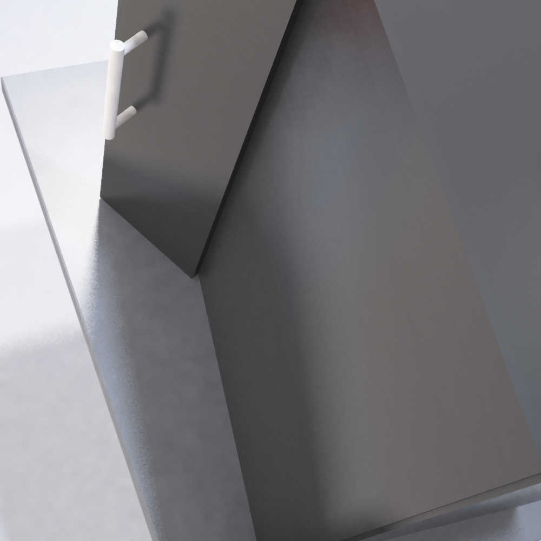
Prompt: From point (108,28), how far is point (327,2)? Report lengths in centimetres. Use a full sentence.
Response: A string stretched from point (108,28) to point (327,2) would measure 158.9 cm.

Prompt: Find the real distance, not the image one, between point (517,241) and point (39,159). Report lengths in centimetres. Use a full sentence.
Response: Taking depth into account, point (517,241) and point (39,159) are 64.1 cm apart.

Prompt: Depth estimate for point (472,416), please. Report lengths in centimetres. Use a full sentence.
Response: Point (472,416) has a depth from the camera of 35.8 cm.

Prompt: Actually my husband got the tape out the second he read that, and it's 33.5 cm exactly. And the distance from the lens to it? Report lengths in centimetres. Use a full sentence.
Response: Measured from the camera, point (472,416) is 33.5 cm away.

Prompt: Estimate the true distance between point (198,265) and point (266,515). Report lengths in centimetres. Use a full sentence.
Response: From point (198,265) to point (266,515) it is 24.9 cm.

